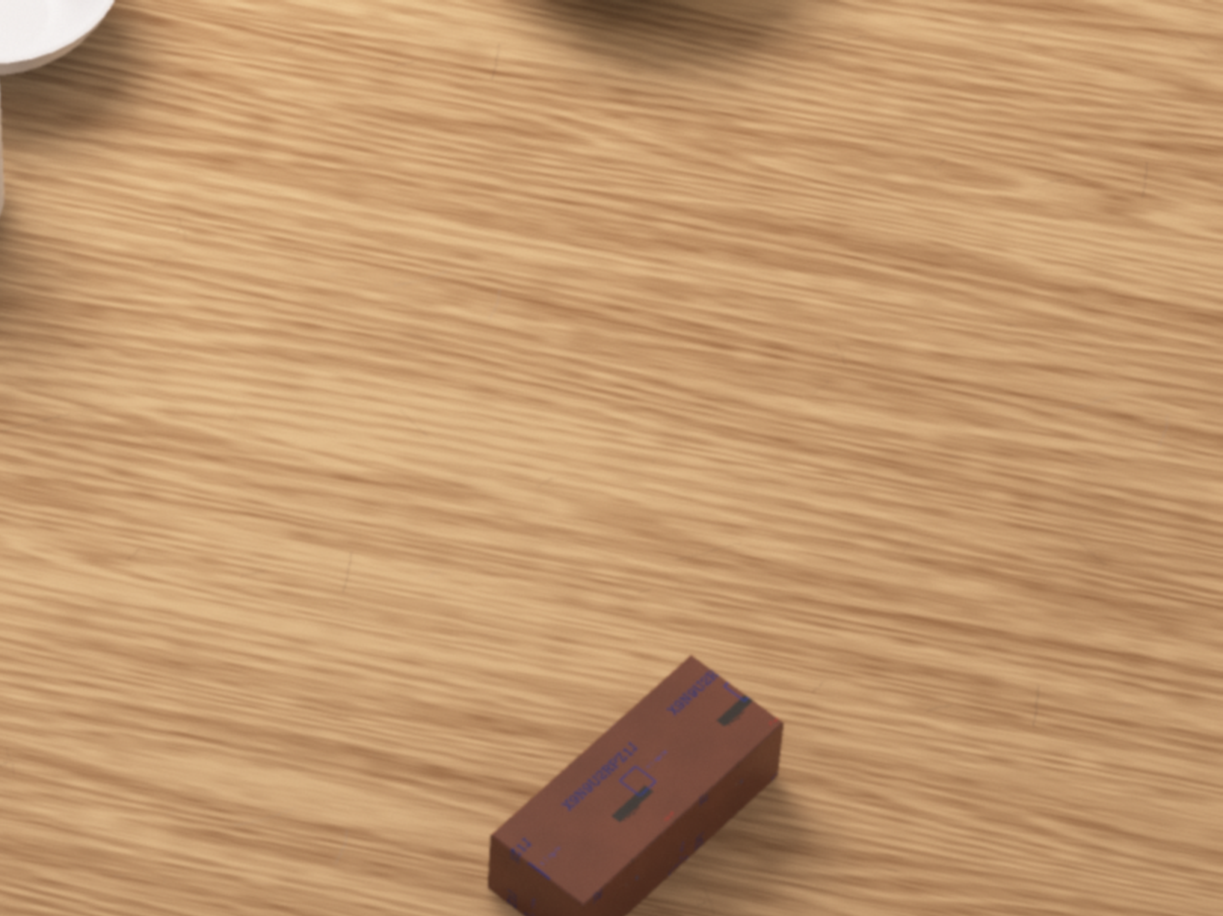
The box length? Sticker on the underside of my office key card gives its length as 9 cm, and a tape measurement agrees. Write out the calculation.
Depth ~ 320.8 cm
Endpoints: (519, 910), (749, 699)
Apparent size = sqrt((749 - 519)**2 + (910 - 699)**2) = 312 px
Focal length ~ 6430 px
Real size = depth * apparent size / focal length = 320.8 * 312 / 6430 = 15.6 cm
